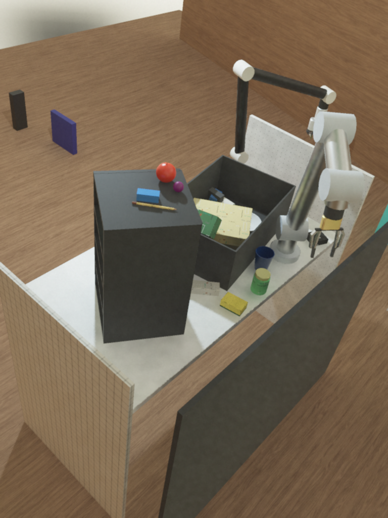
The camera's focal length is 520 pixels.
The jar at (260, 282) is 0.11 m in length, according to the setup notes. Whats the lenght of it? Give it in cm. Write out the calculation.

True span = 11.0 cm (your figure)
No estimate is needed, so the answer is 11.0 cm.
